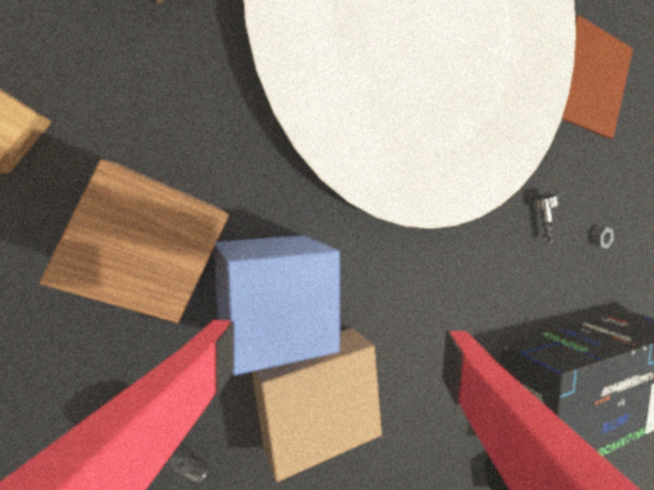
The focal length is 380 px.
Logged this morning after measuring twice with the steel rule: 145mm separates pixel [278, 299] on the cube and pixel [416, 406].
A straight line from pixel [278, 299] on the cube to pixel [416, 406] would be 145mm long.
